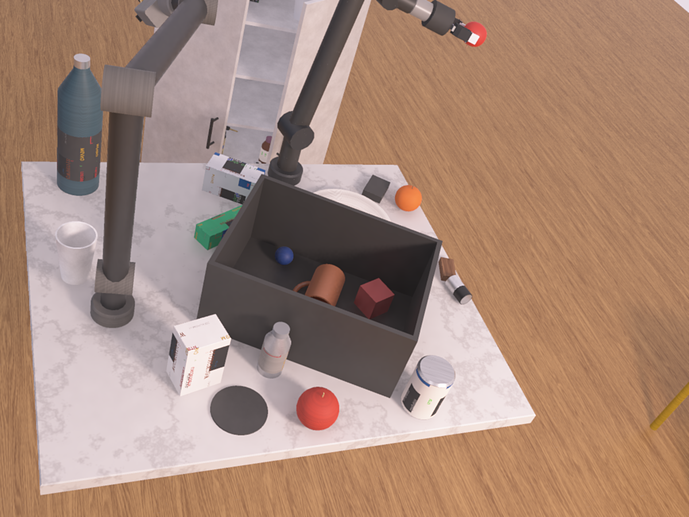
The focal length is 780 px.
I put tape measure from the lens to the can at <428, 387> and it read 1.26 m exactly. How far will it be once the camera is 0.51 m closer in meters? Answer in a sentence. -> That comes to 0.75 m.
